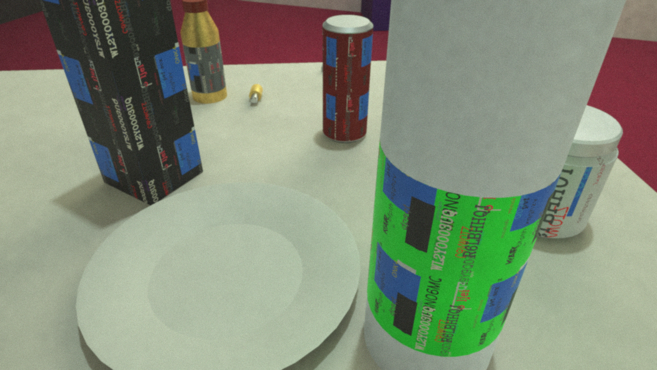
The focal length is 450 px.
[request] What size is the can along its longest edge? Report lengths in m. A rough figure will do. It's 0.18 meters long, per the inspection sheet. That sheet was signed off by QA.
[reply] The overall length of the can works out to 0.18 meters.
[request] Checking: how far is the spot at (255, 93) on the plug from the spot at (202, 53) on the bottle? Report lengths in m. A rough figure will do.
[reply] The direct distance between the spot at (255, 93) on the plug and the spot at (202, 53) on the bottle works out to 0.11 meters.
